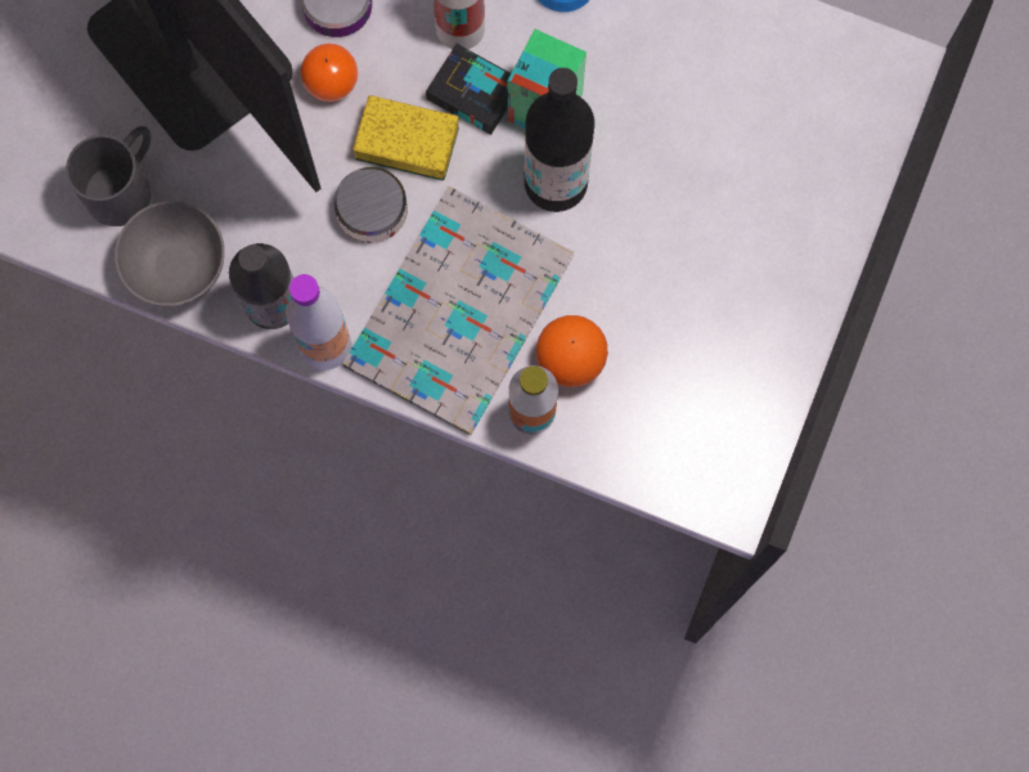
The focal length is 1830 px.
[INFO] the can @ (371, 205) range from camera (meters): 2.13
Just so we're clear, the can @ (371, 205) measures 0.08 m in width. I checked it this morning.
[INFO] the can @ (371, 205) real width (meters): 0.08
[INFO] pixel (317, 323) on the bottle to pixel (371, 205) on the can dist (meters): 0.21
